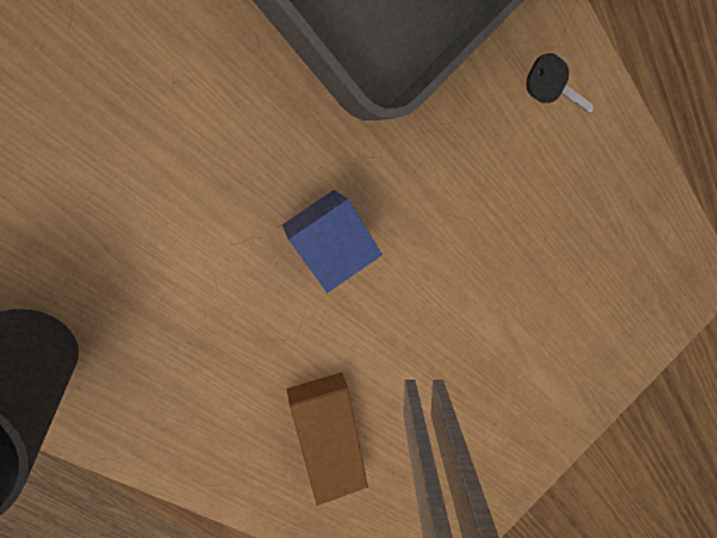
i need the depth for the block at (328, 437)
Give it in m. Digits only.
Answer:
0.268
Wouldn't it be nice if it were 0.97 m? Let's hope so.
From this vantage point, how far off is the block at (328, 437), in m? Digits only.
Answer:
0.268
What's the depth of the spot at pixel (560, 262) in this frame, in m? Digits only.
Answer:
0.301
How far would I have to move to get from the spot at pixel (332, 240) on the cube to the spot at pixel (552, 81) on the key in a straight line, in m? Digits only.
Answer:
0.174
